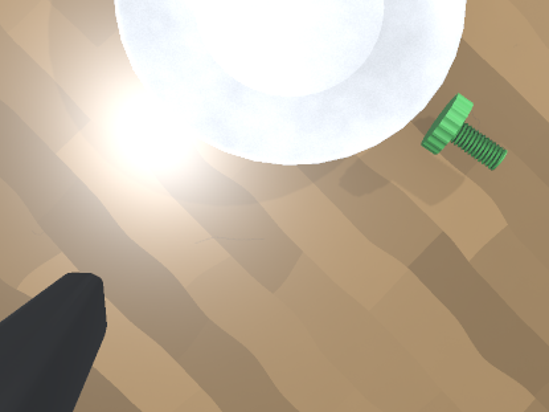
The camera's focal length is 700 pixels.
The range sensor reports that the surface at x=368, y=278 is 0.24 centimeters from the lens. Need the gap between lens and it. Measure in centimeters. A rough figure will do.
Roughly 33 centimeters. The 0.24 centimeters figure must have the wrong number or unit.
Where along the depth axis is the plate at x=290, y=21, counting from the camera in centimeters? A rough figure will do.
roughly 34 centimeters
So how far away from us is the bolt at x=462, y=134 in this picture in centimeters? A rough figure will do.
roughly 32 centimeters
